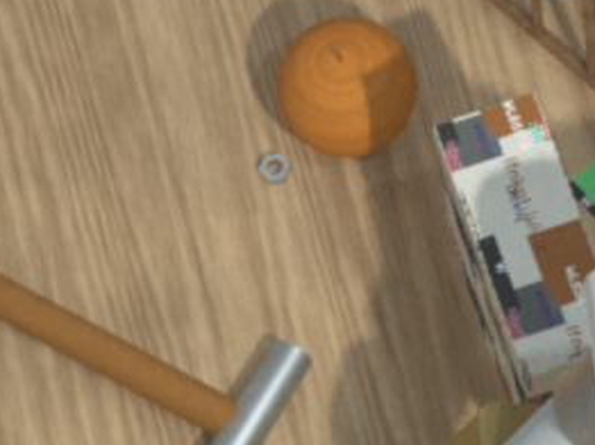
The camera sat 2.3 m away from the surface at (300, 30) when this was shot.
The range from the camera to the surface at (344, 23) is 2.2 m.
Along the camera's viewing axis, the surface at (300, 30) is 2.3 m out.
